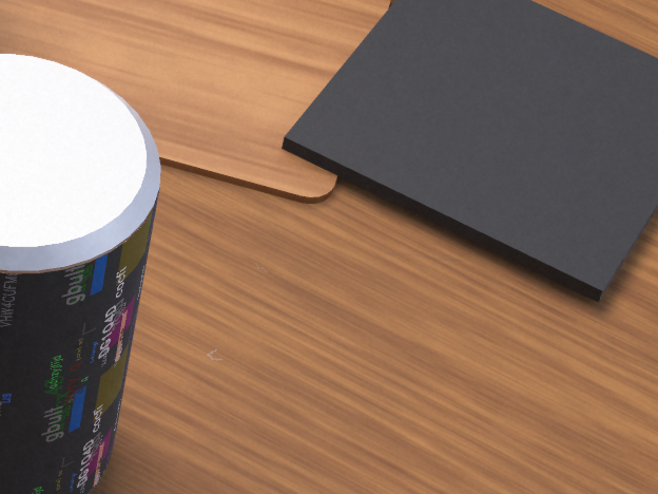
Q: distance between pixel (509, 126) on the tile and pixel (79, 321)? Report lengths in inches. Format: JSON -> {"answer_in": 9}
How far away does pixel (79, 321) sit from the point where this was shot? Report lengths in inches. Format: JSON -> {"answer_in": 24.1}
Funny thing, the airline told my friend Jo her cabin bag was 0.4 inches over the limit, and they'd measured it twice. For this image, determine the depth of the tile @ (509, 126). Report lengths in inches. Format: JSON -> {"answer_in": 31.6}
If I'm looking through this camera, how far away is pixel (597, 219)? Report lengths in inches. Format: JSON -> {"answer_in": 30.7}
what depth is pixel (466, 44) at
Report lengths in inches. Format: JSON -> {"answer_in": 32.5}
